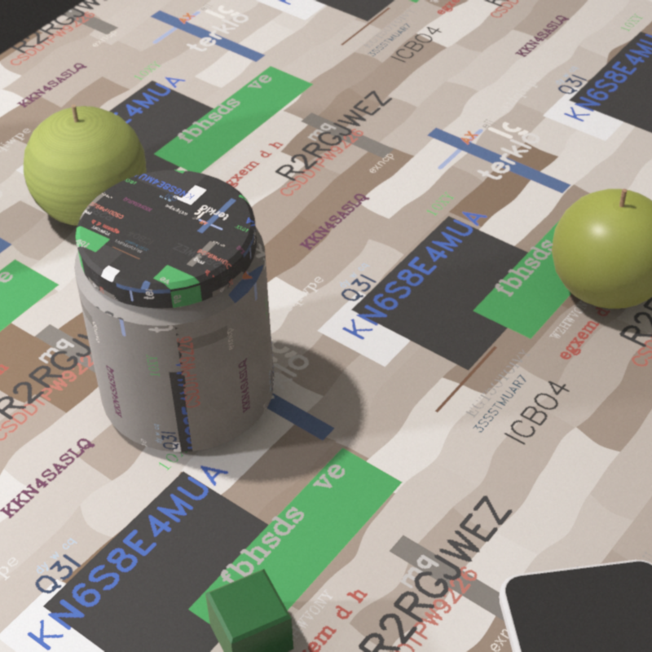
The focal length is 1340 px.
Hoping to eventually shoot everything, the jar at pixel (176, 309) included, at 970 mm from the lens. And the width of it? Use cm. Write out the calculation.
Depth ≈ 60.1 cm
Endpoints: (86, 328), (268, 292)
Size in pixels = sqrt((268 - 86)^2 + (328 - 292)^2) = 186 px
Actual size = depth * size in pixels / focal length = 60.1 * 186 / 1340 = 8.3 cm
